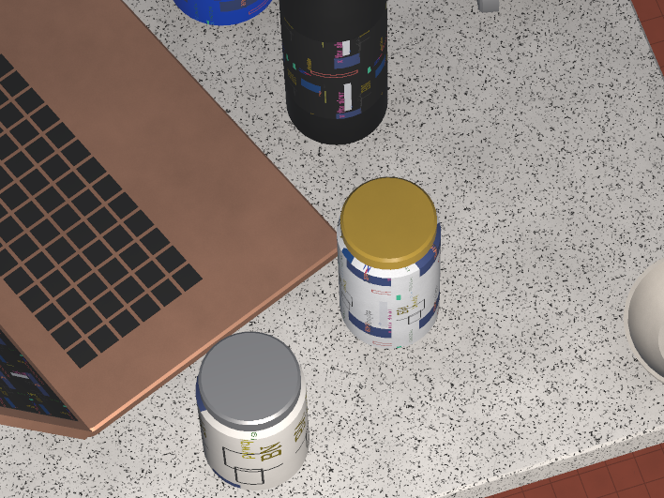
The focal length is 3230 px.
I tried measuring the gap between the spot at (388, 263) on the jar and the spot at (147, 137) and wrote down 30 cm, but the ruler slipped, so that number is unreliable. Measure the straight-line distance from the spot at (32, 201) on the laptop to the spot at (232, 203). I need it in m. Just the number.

0.15

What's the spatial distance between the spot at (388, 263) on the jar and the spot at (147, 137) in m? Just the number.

0.27

